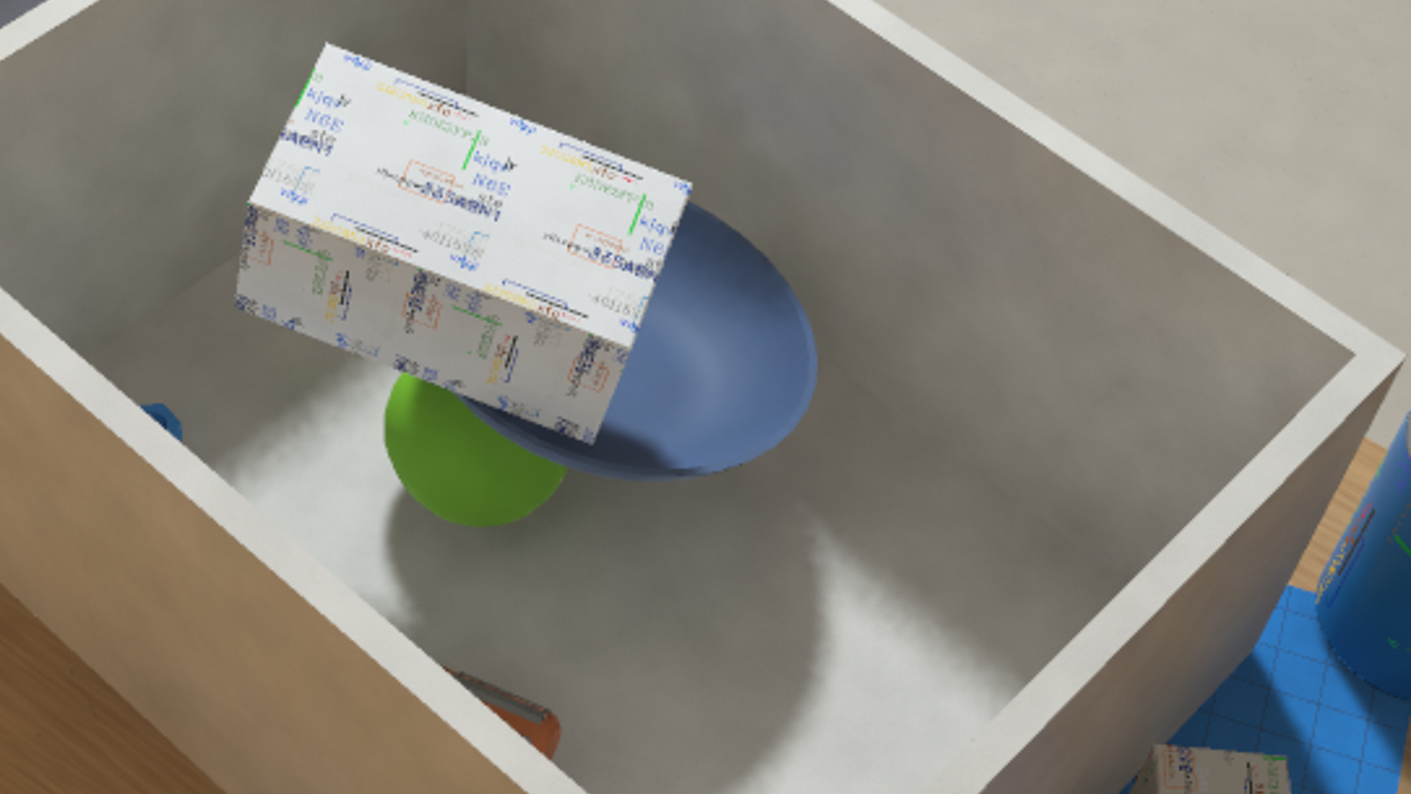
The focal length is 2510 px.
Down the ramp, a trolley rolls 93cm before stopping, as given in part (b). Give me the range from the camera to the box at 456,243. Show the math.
Real span ≈ 12.3 cm
Opposite edges: (266, 169), (643, 314)
Span in the image = √((643 − 266)² + (314 − 169)²) = 404 px
Depth = focal length × real span ÷ span in the image = 2510 × 12.3 ÷ 404 = 76.4 cm
